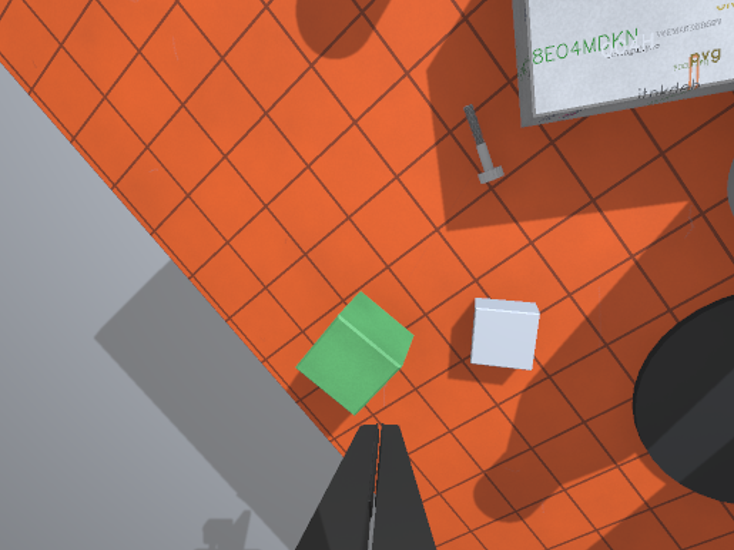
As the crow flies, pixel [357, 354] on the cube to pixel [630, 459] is 14 cm.
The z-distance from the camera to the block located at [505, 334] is 16 cm.
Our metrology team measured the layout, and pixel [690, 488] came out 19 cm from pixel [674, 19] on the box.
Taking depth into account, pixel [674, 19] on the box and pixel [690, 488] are 19 cm apart.
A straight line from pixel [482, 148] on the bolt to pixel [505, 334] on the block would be 8 cm long.
